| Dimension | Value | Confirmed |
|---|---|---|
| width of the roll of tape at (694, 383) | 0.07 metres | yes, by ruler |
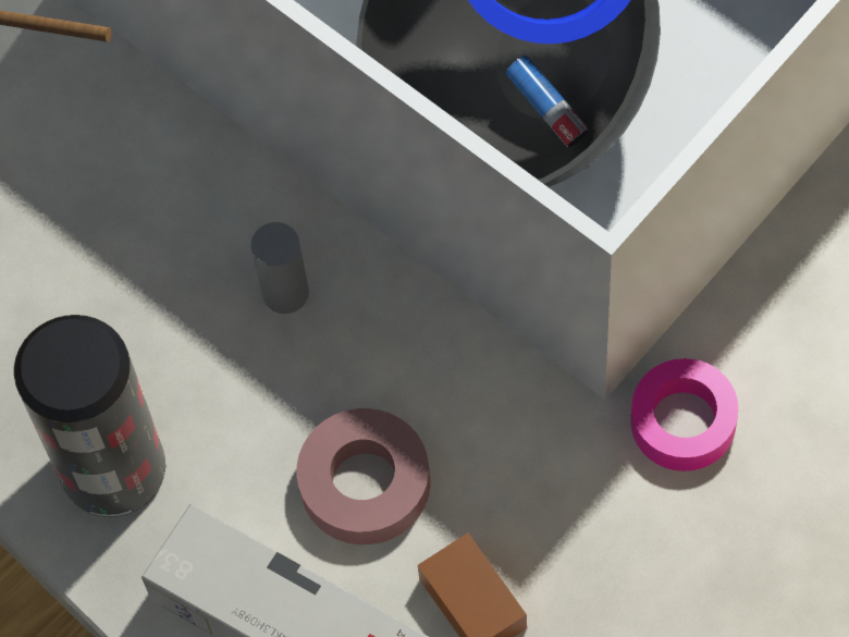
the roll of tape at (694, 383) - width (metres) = 0.07
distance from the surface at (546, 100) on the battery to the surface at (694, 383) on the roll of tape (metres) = 0.22
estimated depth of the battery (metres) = 1.88
